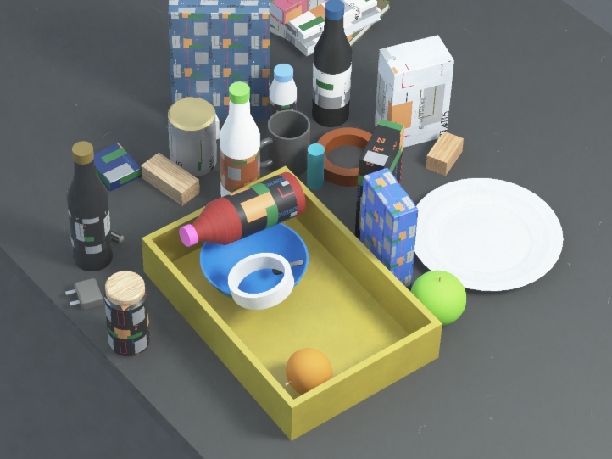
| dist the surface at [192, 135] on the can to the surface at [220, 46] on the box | 15 cm |
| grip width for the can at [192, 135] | 7 cm |
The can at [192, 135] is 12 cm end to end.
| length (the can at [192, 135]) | 12 cm |
